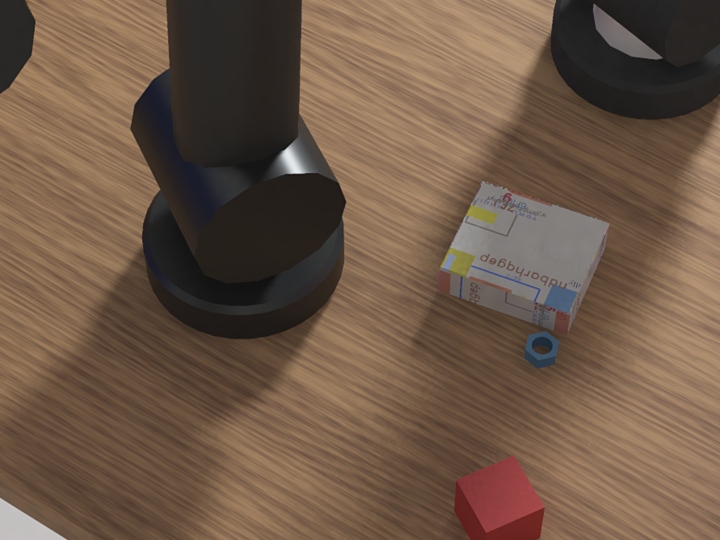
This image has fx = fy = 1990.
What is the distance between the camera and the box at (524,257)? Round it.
Approx. 49 inches

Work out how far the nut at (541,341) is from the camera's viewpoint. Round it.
Approx. 49 inches

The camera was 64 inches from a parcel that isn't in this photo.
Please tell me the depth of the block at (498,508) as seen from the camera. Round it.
Approx. 45 inches

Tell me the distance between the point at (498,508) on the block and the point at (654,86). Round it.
Approx. 13 inches

